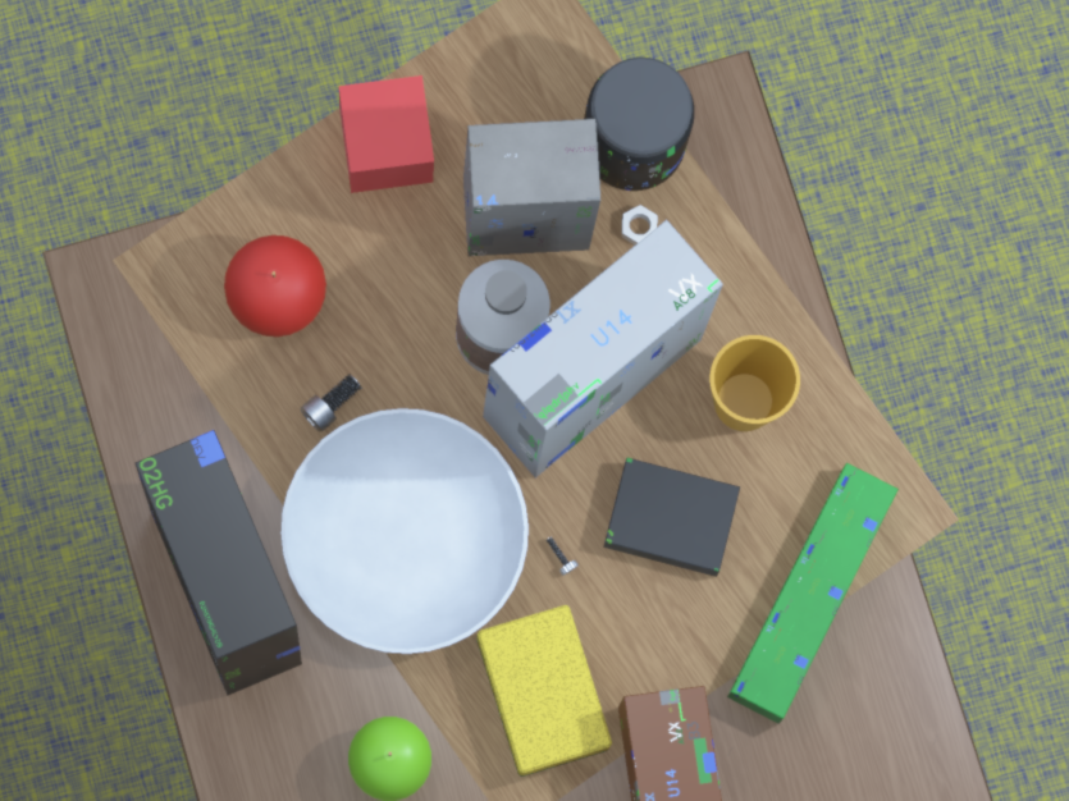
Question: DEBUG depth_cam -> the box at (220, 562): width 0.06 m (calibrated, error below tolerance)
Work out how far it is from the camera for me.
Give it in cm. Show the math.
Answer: Actual size = 6.0 cm (given)
Endpoints: (180, 579), (262, 545)
Size in the image = sqrt((262 - 180)**2 + (579 - 545)**2) = 89 px
Focal length ~ 4240 px
Depth = focal length * actual size / size in the image = 4240 * 6.0 / 89 = 285.8 cm
